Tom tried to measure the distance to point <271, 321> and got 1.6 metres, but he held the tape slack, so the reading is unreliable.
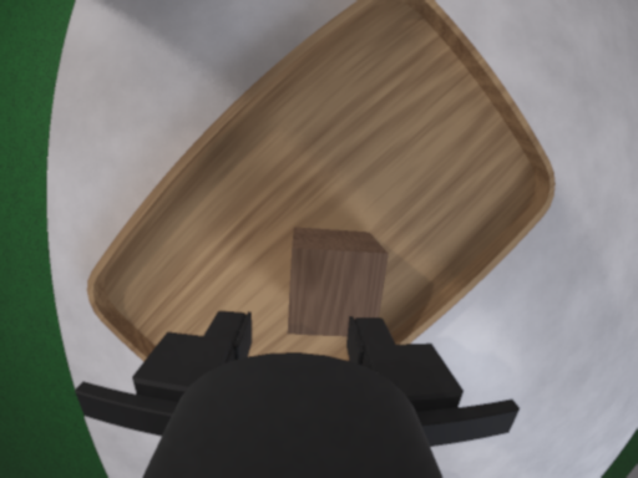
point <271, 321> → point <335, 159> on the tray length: 0.109 metres
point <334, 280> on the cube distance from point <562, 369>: 0.271 metres
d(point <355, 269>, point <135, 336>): 0.16 metres
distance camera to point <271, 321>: 0.205 metres
